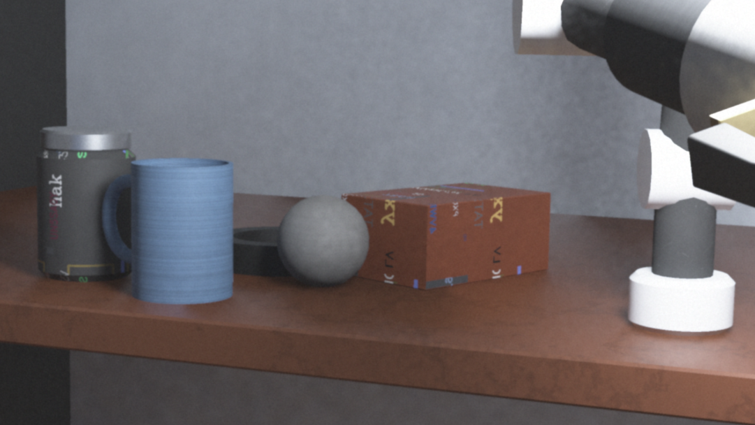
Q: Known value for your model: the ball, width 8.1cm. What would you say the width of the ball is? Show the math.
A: True size = 8.1 cm, as given
So the width is 8.1 cm.
